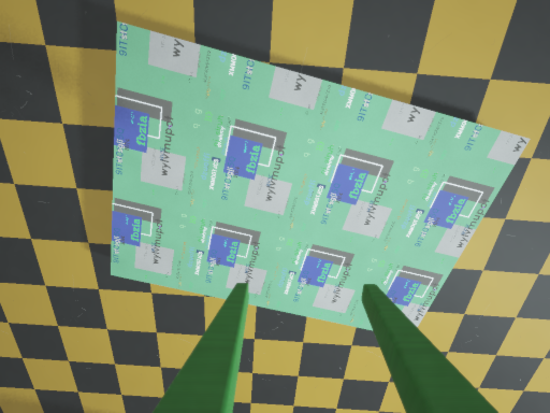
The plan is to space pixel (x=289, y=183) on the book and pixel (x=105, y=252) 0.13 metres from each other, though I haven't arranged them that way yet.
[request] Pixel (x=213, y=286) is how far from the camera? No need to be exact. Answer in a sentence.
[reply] Its depth is about 0.19 metres.
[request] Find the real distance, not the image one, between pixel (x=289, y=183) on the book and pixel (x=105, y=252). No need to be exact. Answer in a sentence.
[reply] They're about 0.15 metres apart.
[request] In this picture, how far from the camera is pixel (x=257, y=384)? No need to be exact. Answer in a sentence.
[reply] I'd say 0.25 metres.
